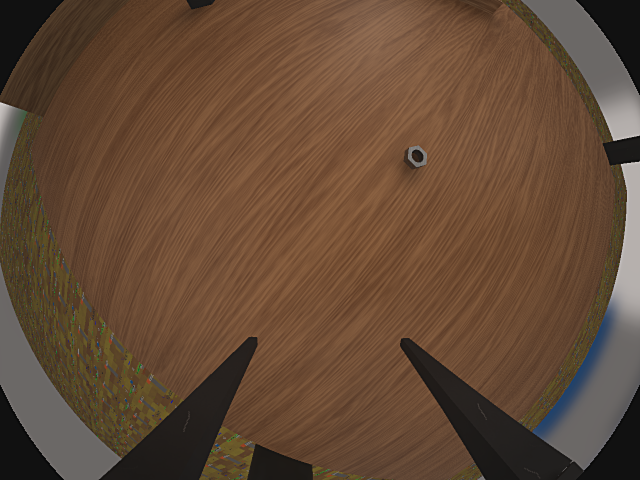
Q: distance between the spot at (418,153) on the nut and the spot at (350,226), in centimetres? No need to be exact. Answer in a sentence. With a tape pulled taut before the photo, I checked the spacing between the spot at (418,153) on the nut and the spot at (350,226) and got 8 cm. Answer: Measured in 3D, the distance from the spot at (418,153) on the nut to the spot at (350,226) is 8 cm.
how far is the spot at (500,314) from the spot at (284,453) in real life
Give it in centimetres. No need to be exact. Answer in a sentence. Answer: Measured in 3D, the distance from the spot at (284,453) to the spot at (500,314) is 30 cm.
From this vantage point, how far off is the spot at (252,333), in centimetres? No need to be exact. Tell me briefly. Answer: The depth of the spot at (252,333) is 16 cm.
